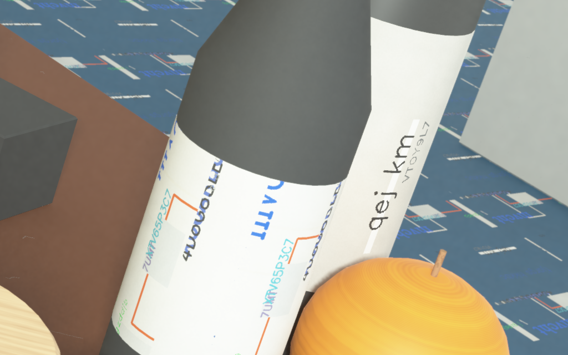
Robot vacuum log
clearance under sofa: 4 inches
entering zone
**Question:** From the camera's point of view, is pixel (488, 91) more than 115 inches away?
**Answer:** Yep

